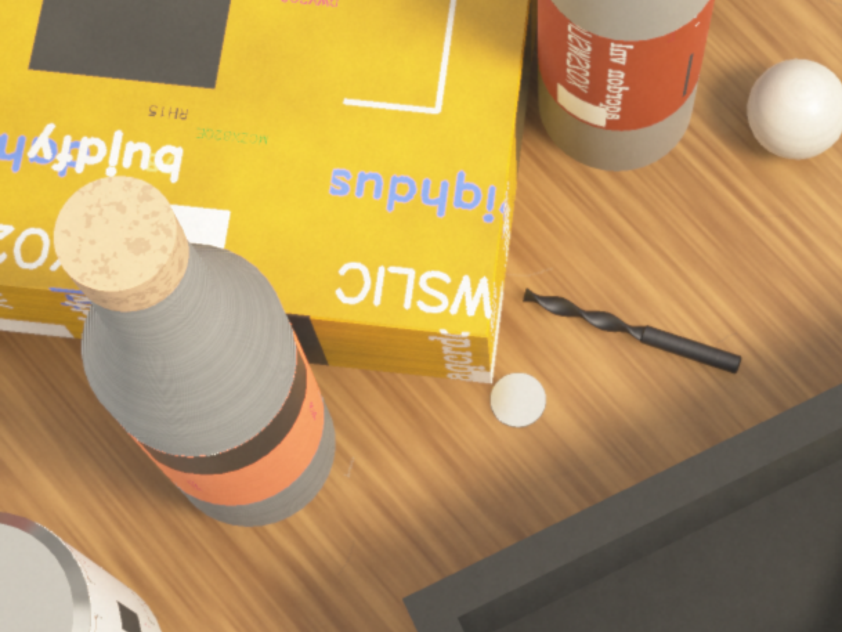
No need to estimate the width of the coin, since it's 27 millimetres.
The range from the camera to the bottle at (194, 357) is 693 millimetres.
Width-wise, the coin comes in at 27 millimetres.
